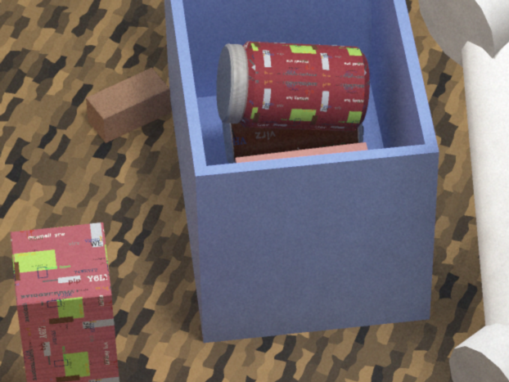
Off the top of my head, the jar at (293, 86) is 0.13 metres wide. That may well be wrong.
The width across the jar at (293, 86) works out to 0.07 metres.
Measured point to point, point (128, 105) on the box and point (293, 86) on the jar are 0.24 metres apart.
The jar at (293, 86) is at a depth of 2.25 metres.
